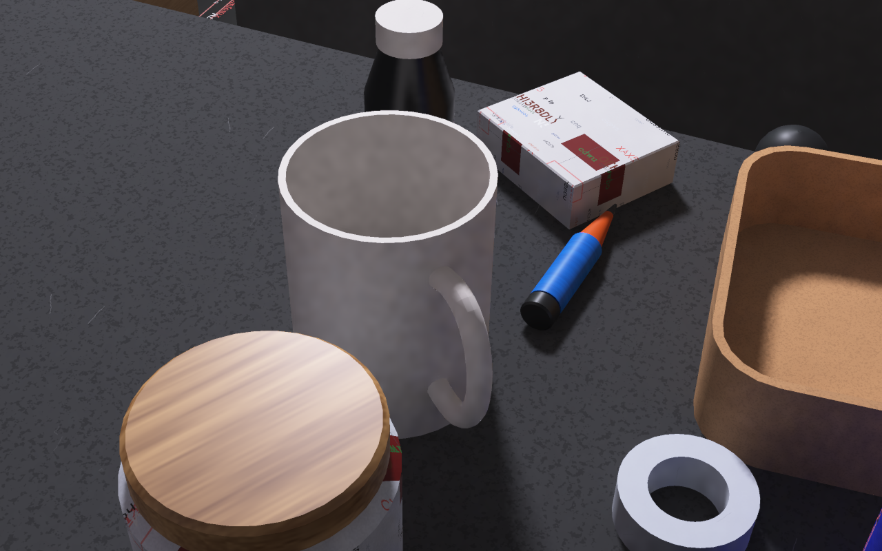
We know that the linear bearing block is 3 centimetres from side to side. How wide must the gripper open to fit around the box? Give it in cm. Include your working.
Depth ≈ 62.9 cm
Opposite edges: (507, 177), (642, 115)
Apparent size = √((642 - 507)² + (177 - 115)²) = 149 px
Focal length ≈ 1150 px
Actual size = depth × apparent size / focal length = 62.9 × 149 / 1150 = 8.1 cm
